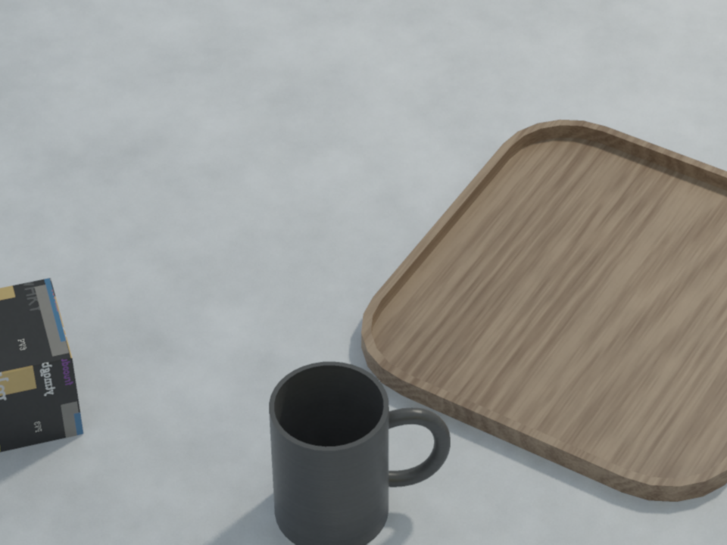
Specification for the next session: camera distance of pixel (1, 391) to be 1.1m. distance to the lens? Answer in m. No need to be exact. Around 1.3m
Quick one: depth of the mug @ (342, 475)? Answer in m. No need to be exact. Around 1.2m
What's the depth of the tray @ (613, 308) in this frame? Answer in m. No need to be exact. Around 1.4m
